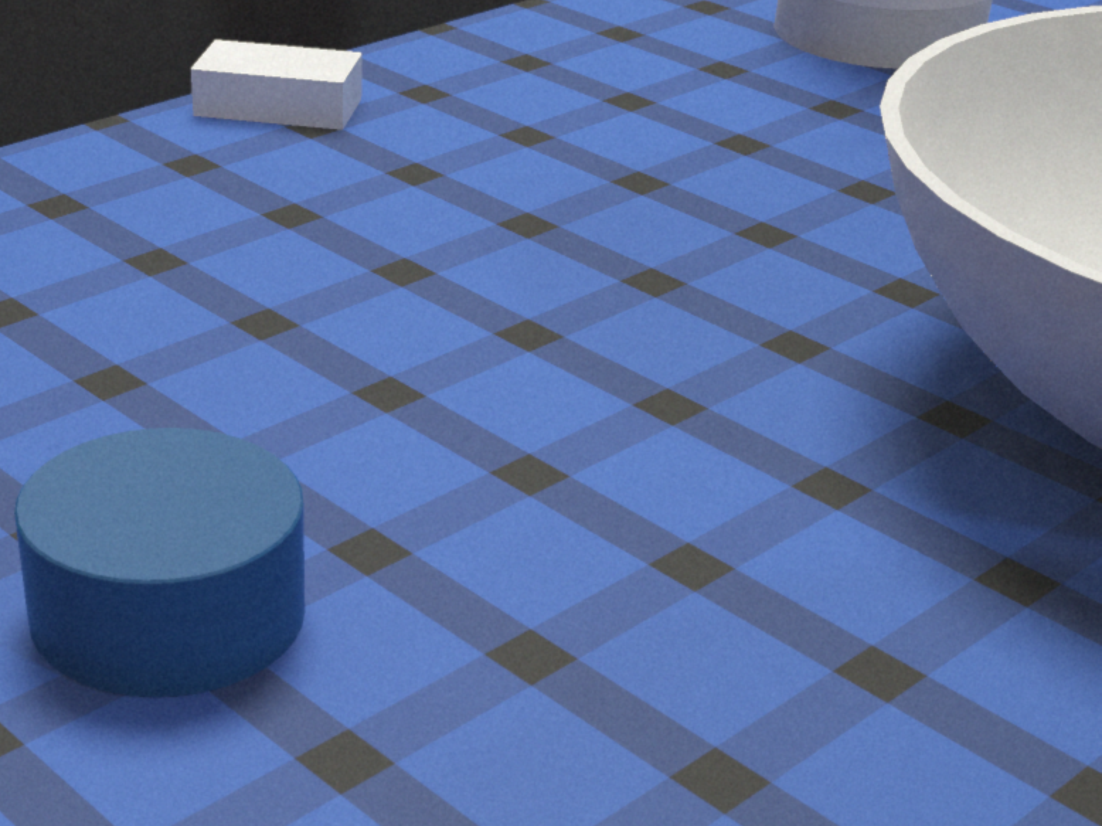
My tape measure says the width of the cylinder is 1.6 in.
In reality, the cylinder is 1.6 in wide.
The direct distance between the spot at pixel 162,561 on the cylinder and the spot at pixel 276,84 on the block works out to 8.6 in.
